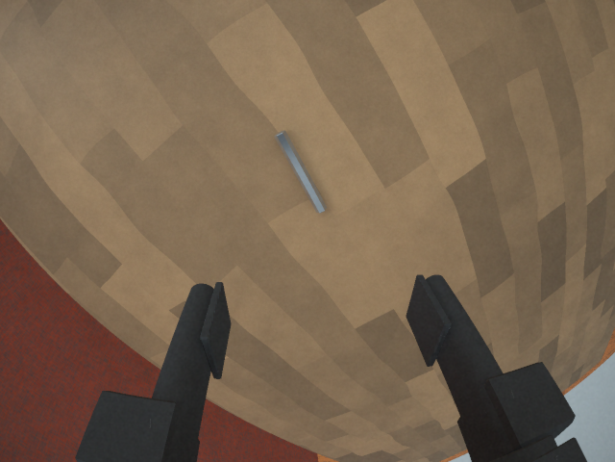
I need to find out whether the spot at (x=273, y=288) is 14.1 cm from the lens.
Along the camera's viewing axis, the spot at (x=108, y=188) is 19.1 cm out.
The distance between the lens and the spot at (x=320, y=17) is 15.3 cm.
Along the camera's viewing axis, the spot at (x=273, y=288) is 24.8 cm out.
